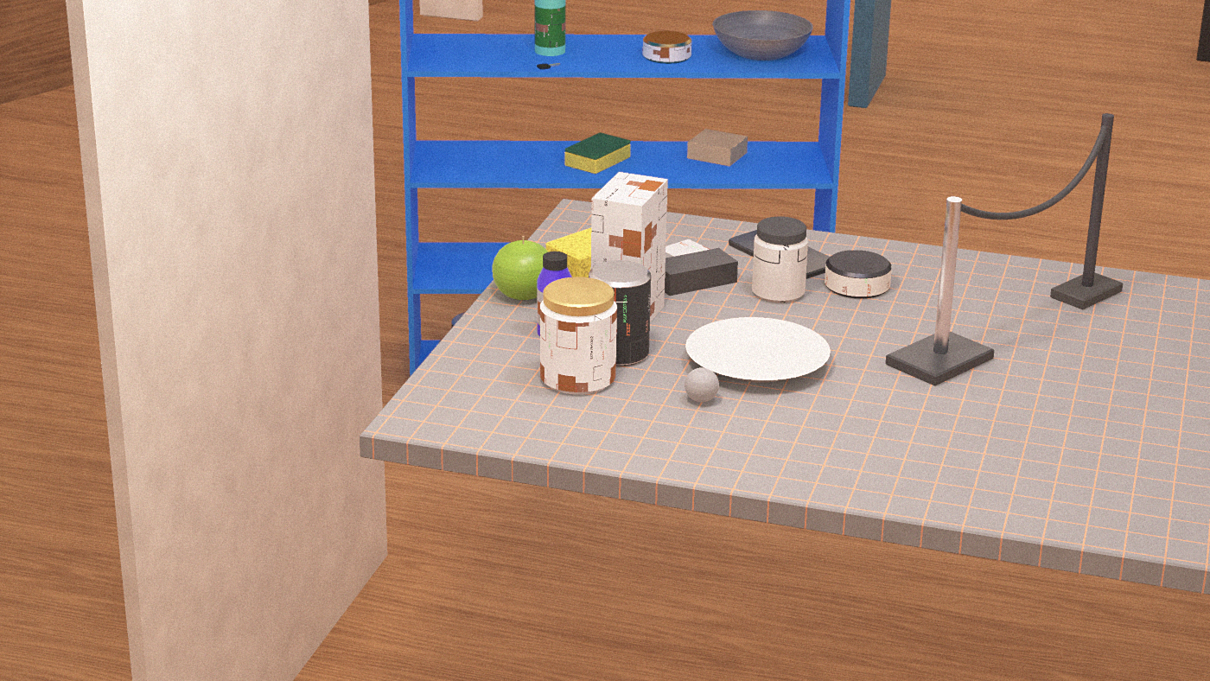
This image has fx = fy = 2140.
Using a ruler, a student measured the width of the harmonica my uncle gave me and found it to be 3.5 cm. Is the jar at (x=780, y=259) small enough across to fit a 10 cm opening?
Yes

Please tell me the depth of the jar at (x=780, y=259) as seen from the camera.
270 cm

